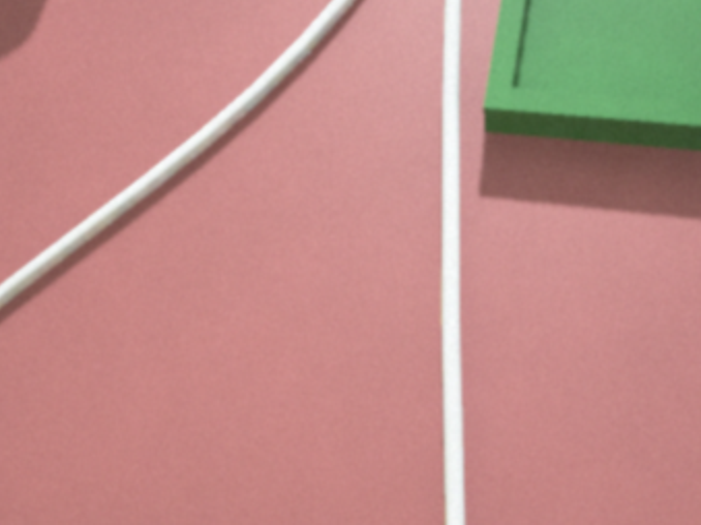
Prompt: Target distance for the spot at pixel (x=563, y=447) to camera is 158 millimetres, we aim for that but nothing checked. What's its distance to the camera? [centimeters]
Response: The depth at the spot at pixel (x=563, y=447) is 19.8 cm.

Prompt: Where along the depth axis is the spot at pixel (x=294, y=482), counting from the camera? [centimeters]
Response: Along the camera's viewing axis, the spot at pixel (x=294, y=482) is 21 cm out.

